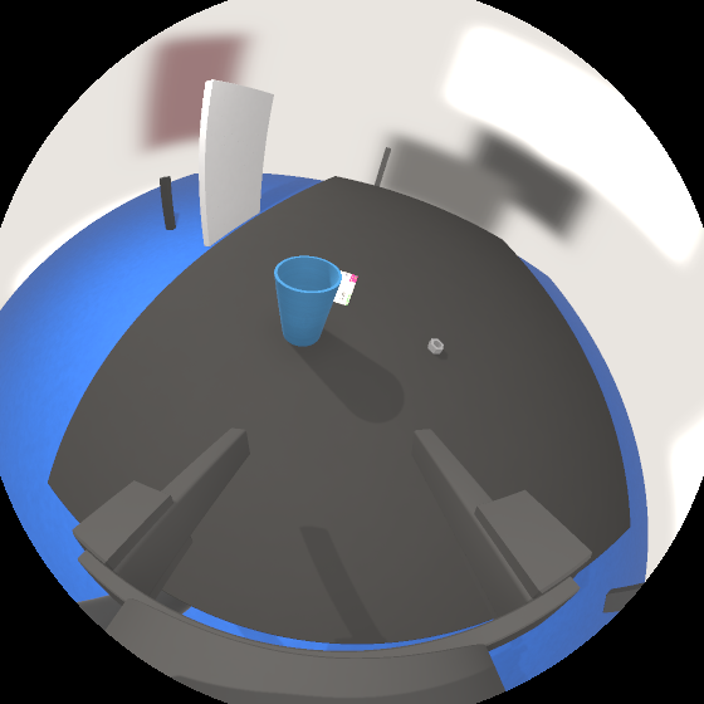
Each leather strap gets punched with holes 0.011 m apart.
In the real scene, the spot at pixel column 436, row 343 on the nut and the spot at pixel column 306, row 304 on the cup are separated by 0.196 m, point to point.
